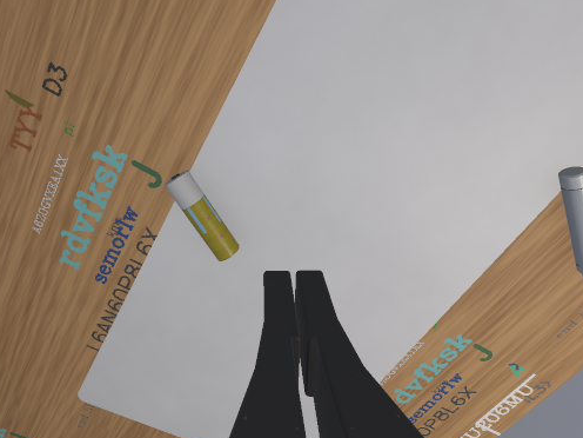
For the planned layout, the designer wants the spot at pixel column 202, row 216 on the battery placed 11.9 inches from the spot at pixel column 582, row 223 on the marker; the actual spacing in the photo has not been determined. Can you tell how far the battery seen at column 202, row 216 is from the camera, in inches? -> 7.9 inches.
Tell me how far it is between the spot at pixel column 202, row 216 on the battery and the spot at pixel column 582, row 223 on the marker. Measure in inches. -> 10.1 inches.
